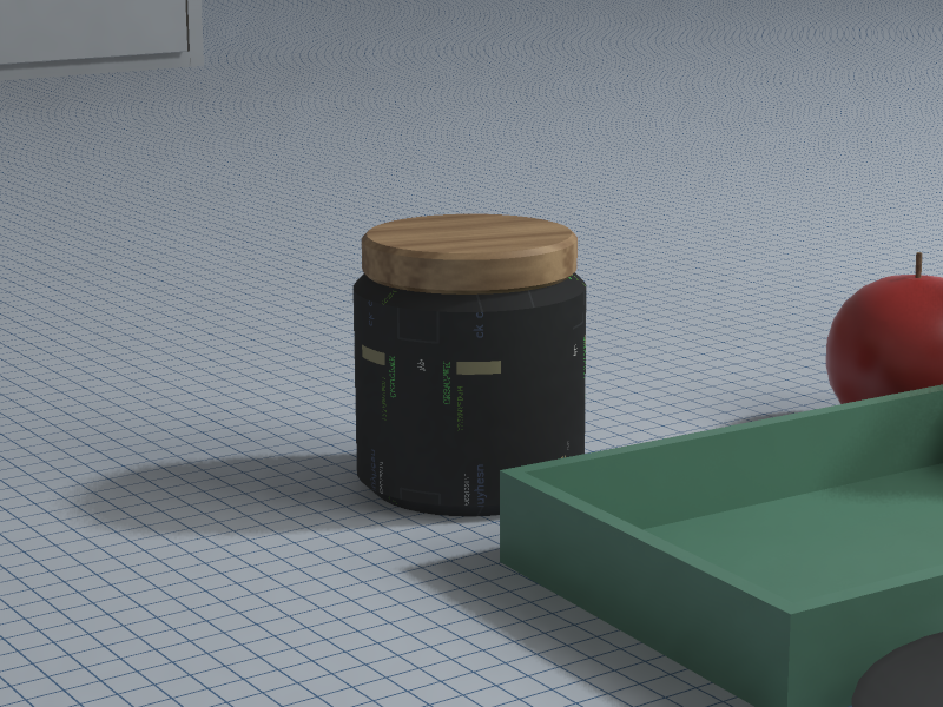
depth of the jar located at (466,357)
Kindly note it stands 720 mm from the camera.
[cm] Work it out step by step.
Depth = 72.0 cm (your figure)
No estimate is needed, so the answer is 72.0 cm.
